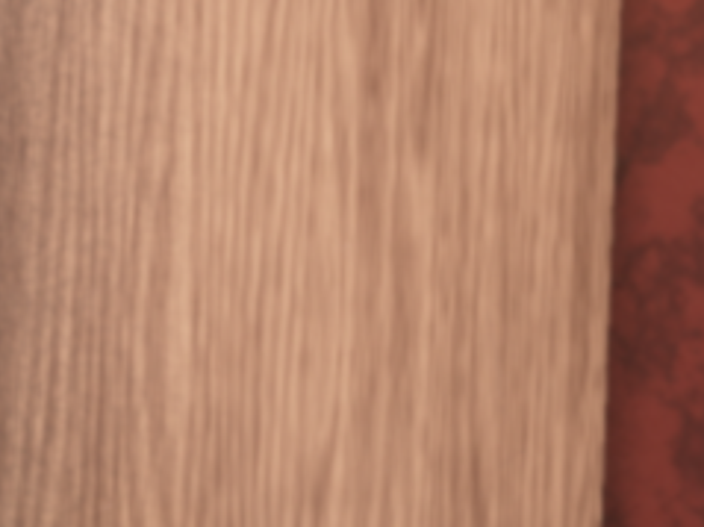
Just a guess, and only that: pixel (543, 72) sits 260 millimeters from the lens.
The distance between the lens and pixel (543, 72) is 408 millimeters.
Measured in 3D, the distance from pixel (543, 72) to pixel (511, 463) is 162 millimeters.
